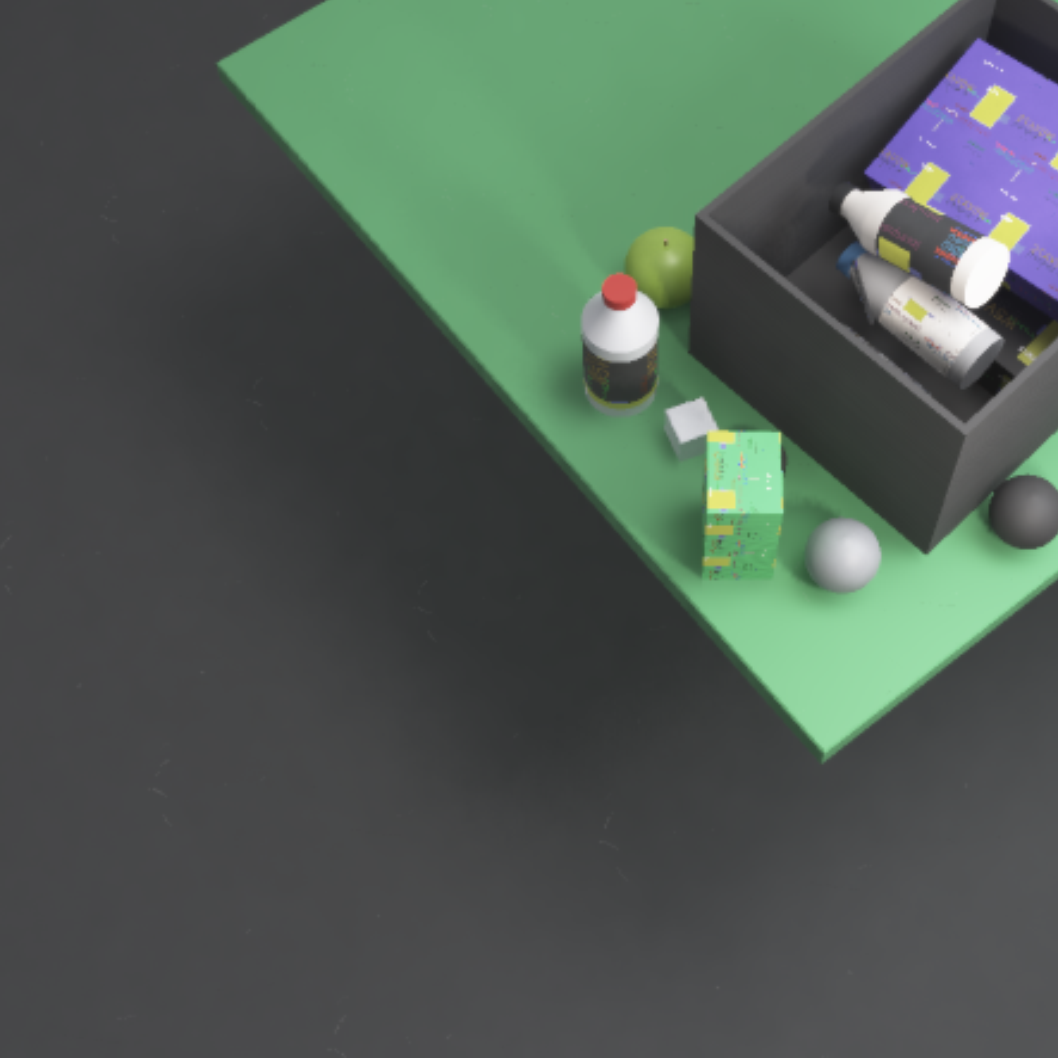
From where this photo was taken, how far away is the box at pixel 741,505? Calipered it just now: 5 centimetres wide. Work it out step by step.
True size = 5.0 cm (your figure)
Edge pixels: (703, 506), (782, 506)
Size in the image = 782 - 703 = 79 px
Focal length ≈ 1810 px
Depth = focal length · true size / size in the image = 1810 · 5.0 / 79 = 114.6 cm
